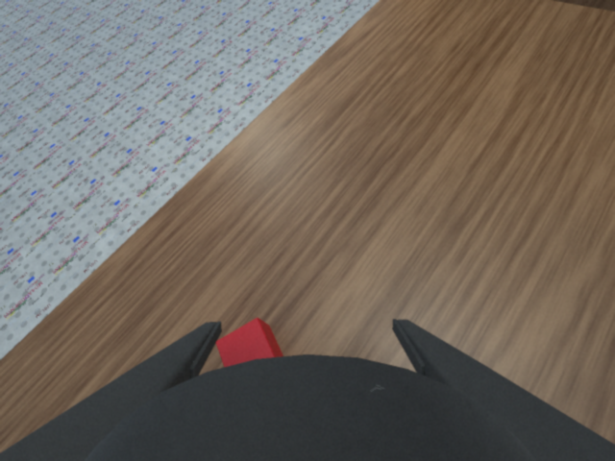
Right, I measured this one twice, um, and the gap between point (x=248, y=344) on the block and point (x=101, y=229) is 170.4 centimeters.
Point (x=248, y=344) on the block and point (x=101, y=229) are 170.4 centimeters apart.
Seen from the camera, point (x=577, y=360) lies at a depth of 25.1 centimeters.
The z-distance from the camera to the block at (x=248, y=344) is 25.7 centimeters.
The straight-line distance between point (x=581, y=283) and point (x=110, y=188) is 203.1 centimeters.
